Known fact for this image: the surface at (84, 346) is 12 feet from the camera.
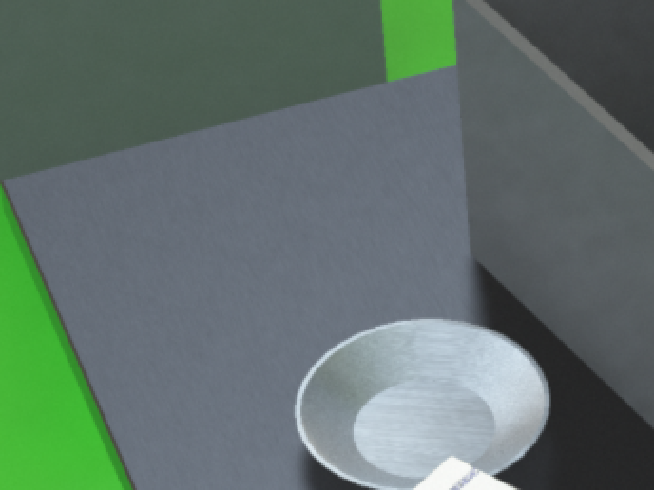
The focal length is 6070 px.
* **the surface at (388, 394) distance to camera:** 12 feet.
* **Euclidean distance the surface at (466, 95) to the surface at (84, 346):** 1 foot.
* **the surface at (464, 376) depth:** 12 feet.
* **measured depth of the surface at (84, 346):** 12 feet.
